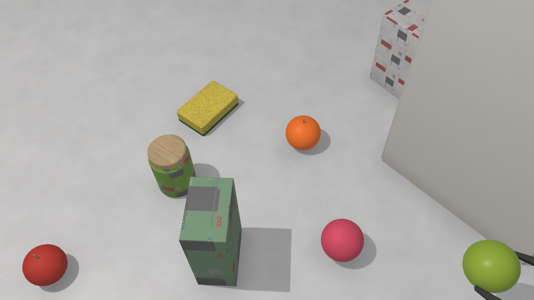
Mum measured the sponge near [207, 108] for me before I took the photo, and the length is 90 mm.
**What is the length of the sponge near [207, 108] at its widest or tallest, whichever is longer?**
90 mm

